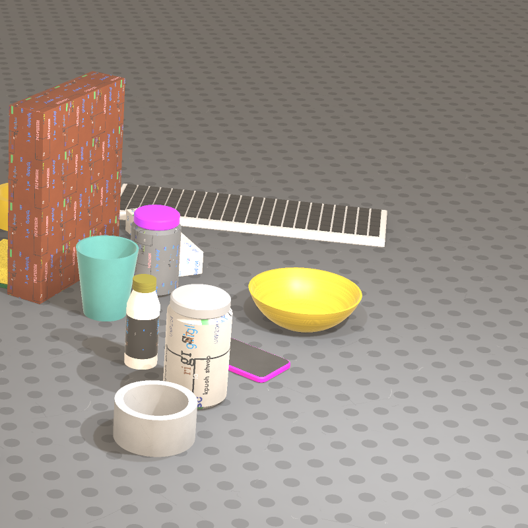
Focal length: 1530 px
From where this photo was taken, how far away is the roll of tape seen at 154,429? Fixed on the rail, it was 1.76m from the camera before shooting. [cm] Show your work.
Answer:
Depth: about 176.0 cm (as stated)
So the depth is 176.0 cm.
